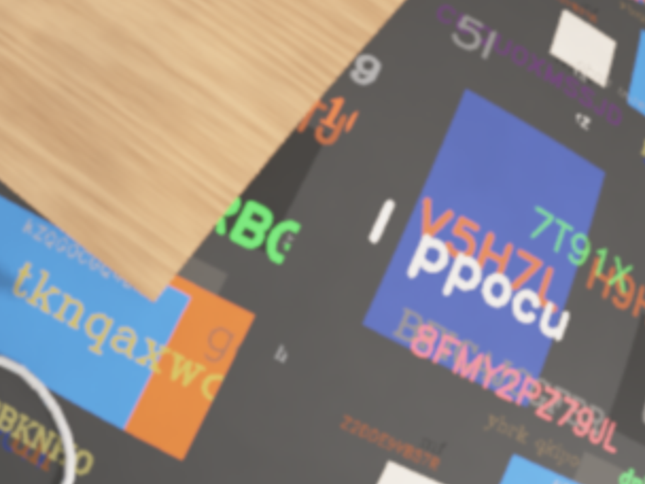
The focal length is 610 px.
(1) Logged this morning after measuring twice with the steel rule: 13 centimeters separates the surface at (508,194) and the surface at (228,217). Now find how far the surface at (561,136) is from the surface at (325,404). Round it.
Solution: 18 centimeters
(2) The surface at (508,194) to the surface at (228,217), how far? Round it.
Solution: 13 centimeters
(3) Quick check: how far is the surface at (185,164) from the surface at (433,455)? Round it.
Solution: 16 centimeters
